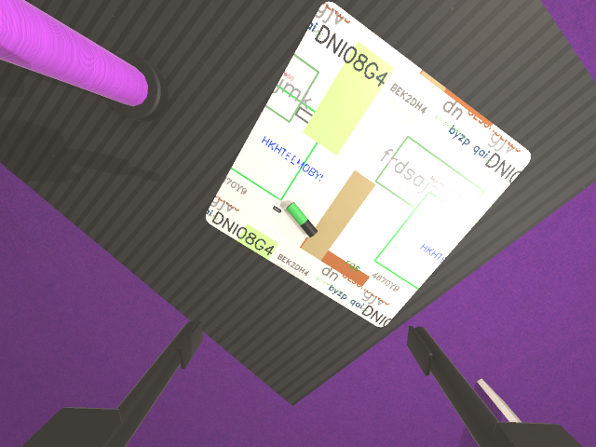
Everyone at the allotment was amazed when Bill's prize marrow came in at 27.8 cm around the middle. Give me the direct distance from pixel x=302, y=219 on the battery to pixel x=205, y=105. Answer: approx. 23.9 cm
